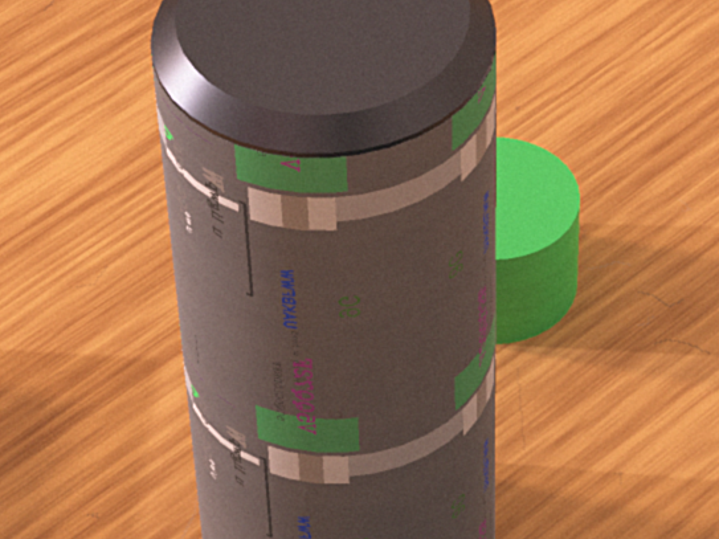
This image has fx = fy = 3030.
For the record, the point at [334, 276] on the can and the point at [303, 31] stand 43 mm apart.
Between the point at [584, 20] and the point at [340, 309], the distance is 234 mm.
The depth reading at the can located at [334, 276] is 527 mm.
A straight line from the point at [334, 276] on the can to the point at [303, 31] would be 43 mm long.
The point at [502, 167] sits 674 mm from the camera.
